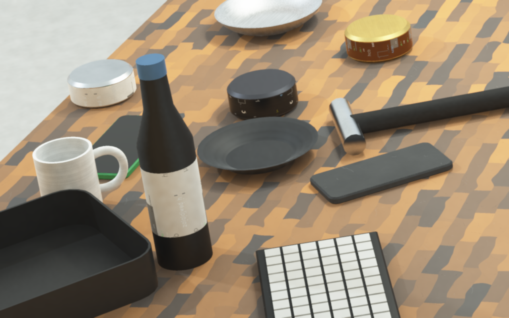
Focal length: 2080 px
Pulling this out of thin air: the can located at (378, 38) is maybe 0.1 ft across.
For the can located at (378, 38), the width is 0.3 ft.
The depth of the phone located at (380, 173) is 7.6 ft.
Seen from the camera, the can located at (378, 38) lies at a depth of 8.6 ft.
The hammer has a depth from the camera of 8 ft.
